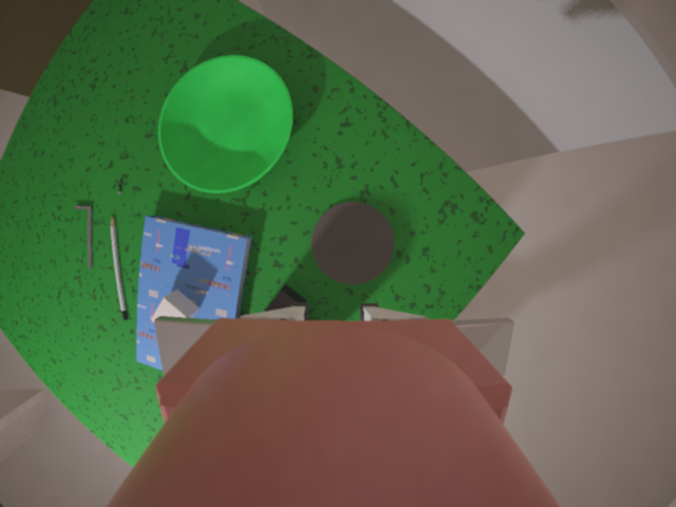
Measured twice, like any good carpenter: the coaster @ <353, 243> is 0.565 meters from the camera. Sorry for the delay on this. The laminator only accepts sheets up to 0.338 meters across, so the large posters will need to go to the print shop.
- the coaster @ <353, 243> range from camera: 0.565 meters
